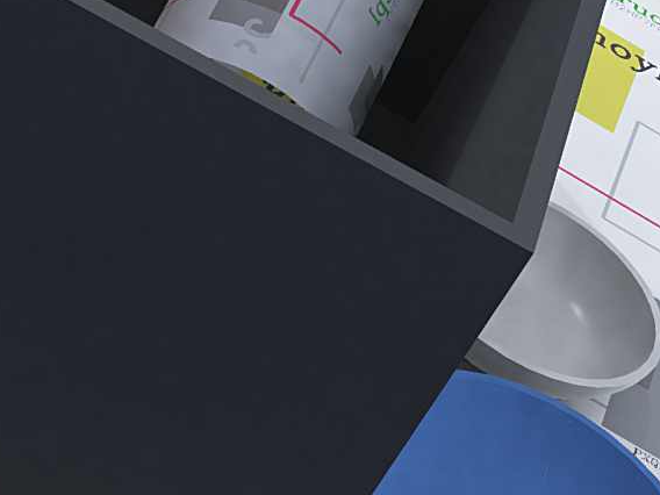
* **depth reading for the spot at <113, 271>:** 49.2 cm.
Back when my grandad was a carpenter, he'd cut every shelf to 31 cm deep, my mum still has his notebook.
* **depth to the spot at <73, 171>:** 48.2 cm.
